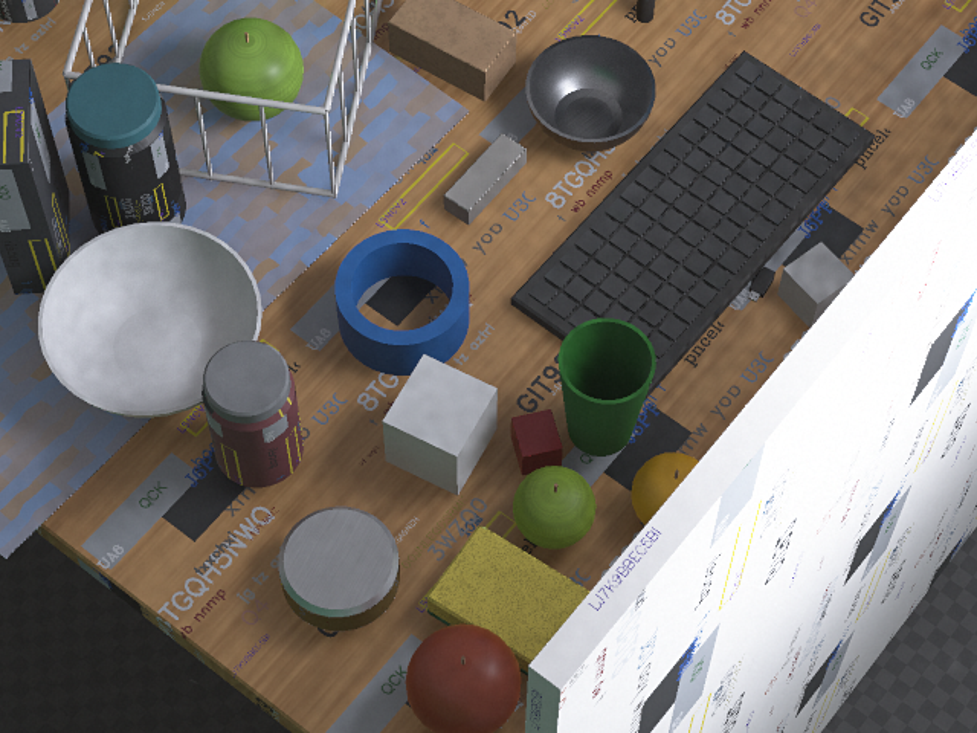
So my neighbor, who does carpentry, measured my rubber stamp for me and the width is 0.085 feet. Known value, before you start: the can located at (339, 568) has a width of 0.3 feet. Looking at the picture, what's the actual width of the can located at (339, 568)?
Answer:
0.3 feet.
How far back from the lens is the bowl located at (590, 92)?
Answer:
6.6 feet.
